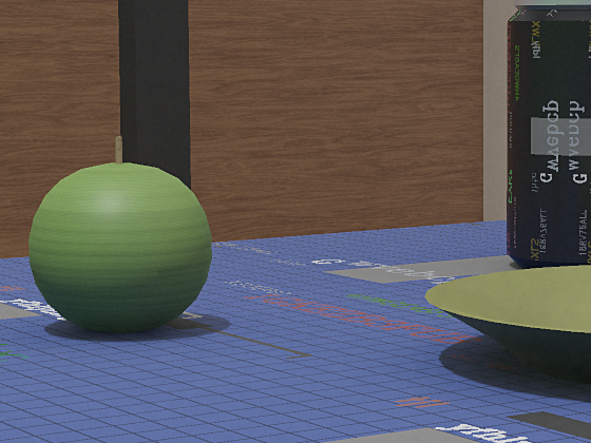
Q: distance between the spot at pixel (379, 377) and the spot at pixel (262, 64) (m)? 4.061 m
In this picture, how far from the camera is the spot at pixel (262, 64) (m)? 4.688 m
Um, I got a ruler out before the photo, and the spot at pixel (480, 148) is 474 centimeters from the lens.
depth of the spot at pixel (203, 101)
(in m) 4.21 m
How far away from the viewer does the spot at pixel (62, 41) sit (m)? 3.978 m
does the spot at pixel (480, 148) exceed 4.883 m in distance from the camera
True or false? false
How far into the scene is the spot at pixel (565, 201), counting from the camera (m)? 0.819 m
